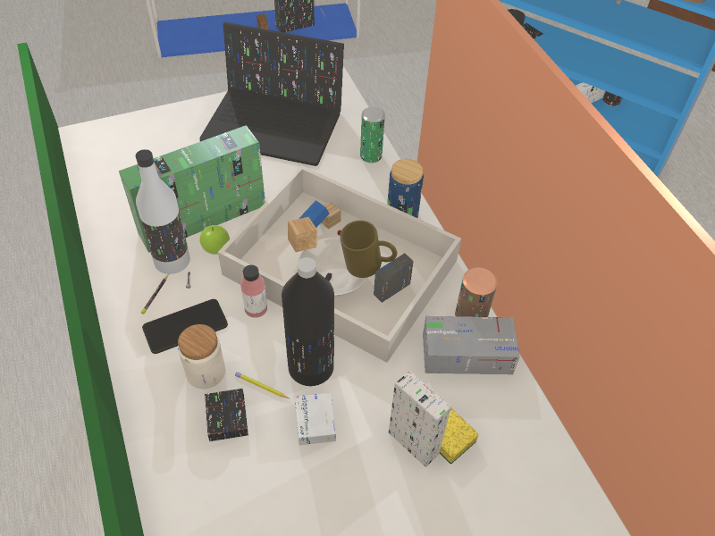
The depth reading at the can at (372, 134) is 1.7 m.
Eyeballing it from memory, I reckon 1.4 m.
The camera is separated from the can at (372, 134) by 1.7 m.
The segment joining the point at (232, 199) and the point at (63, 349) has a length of 0.99 m.
